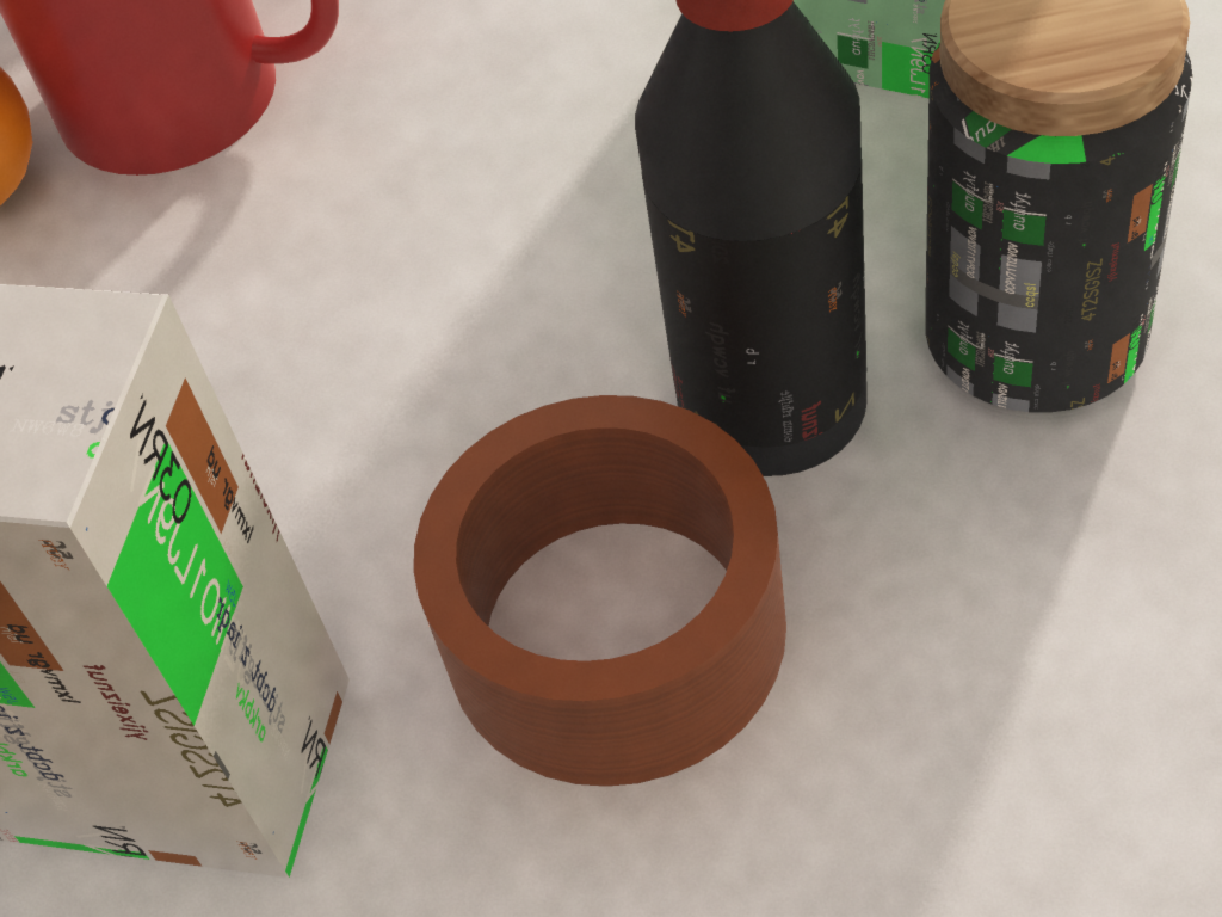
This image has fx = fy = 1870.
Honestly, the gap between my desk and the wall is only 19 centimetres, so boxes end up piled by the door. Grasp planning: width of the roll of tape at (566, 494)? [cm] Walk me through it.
Distance ≈ 49.9 cm
Endpoints: (441, 654), (776, 525)
Size in pixels = sqrt((776 - 441)^2 + (654 - 525)^2) = 359 px
True size = distance * size in pixels / focal length = 49.9 * 359 / 1870 = 9.6 cm
